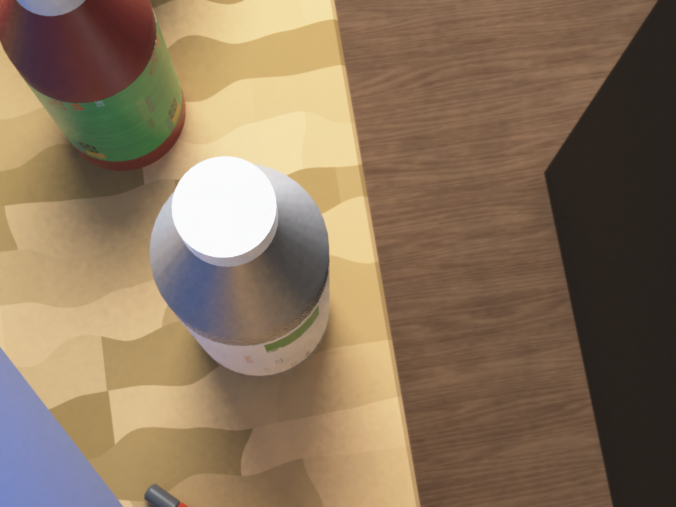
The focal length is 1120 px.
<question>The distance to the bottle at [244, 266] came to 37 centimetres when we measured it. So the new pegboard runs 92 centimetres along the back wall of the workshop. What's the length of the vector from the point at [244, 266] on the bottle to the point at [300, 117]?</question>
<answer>Straight line: 21 centimetres.</answer>
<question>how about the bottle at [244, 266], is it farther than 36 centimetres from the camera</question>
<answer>Yes.</answer>
